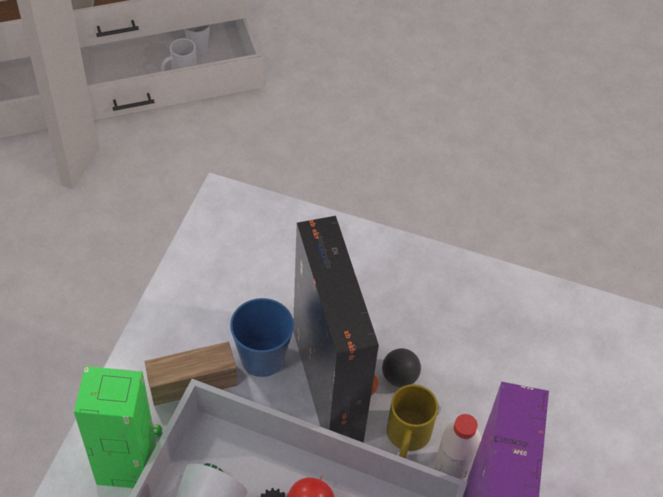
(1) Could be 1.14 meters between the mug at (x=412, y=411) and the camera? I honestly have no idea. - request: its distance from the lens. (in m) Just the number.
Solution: 1.59
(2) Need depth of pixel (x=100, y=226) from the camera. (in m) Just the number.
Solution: 2.75
